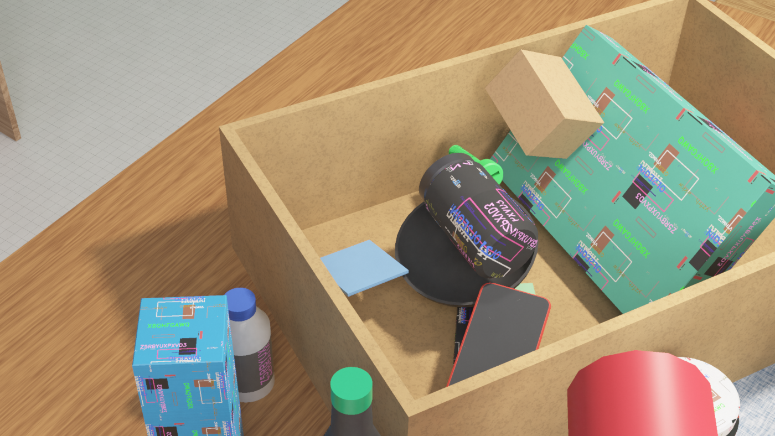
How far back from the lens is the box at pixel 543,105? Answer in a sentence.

The distance between the lens and the box at pixel 543,105 is 111.9 cm.

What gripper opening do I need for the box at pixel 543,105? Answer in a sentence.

The width across the box at pixel 543,105 works out to 9.2 cm.

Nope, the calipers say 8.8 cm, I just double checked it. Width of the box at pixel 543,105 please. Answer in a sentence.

The physical width of the box at pixel 543,105 comes out to 8.8 cm.

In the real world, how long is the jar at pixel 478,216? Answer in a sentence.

The span of the jar at pixel 478,216 along its longest direction is 13 cm.

